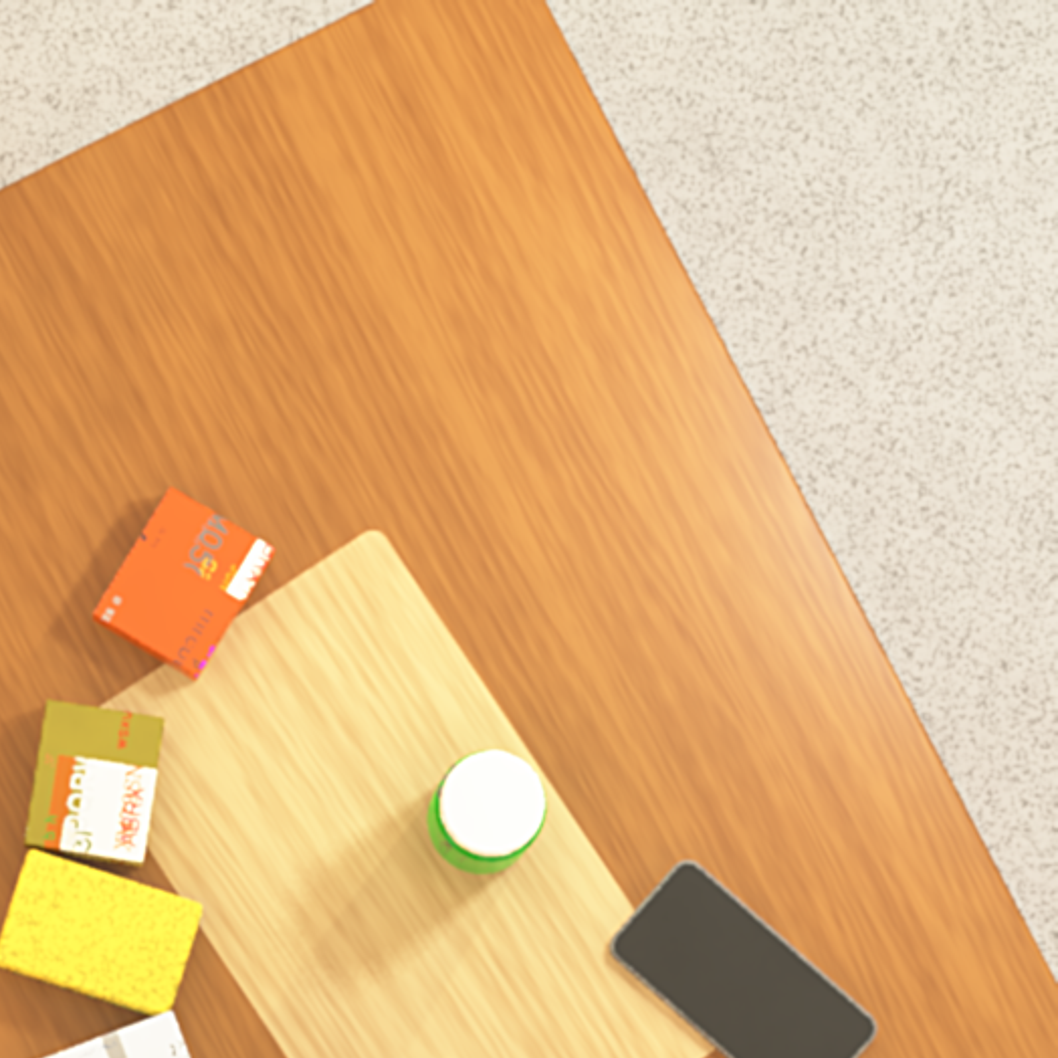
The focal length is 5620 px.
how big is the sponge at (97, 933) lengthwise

Around 0.1 m.

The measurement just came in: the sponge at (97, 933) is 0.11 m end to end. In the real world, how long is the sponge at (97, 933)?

0.11 m.

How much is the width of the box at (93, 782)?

Around 0.07 m.

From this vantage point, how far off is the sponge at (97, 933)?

Around 3.37 m.

